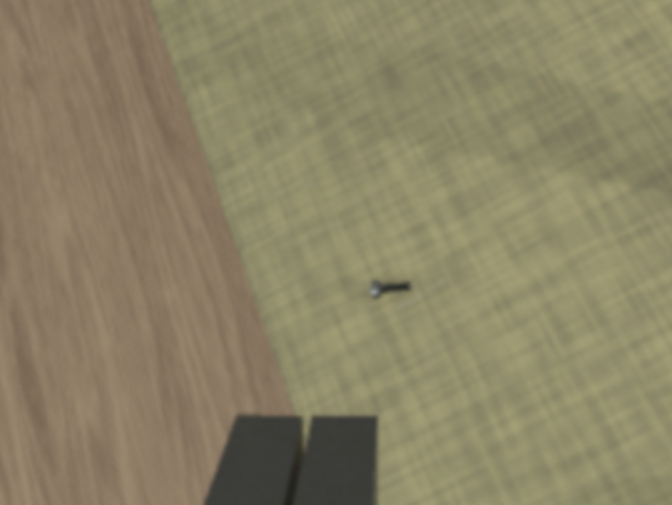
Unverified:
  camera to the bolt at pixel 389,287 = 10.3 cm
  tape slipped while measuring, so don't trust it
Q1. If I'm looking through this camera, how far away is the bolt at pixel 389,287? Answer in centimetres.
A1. 42.8 cm

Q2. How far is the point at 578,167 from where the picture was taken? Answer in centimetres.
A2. 42.5 cm

